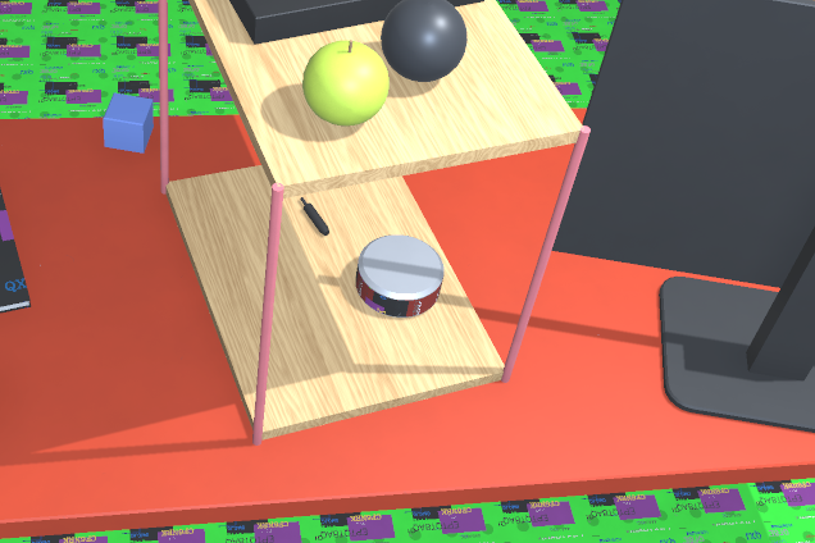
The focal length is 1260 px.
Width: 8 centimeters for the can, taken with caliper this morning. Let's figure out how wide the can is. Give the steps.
Actual size = 8.0 cm (your figure)
No estimate is needed, so the answer is 8.0 cm.
